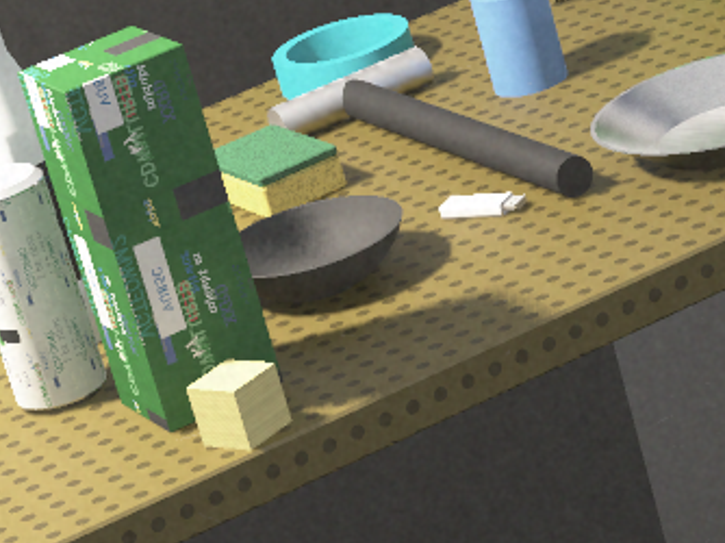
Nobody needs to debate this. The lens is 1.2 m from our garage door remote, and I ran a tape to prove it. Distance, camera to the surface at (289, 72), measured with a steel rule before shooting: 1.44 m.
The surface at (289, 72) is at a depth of 1.44 m.
